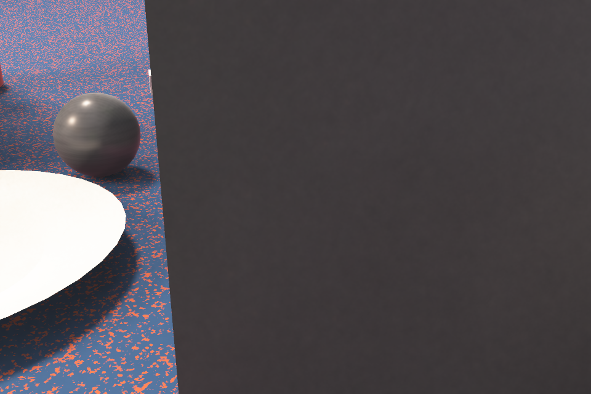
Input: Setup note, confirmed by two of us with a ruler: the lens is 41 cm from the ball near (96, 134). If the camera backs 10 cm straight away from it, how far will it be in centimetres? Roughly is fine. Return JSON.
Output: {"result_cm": 51}
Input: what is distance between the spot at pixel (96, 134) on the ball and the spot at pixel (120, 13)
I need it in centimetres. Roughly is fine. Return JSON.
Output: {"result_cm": 113}
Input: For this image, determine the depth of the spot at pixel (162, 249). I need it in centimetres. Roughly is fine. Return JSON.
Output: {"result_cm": 34}
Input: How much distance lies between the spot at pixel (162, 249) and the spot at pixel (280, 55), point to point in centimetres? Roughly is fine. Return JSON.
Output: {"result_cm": 20}
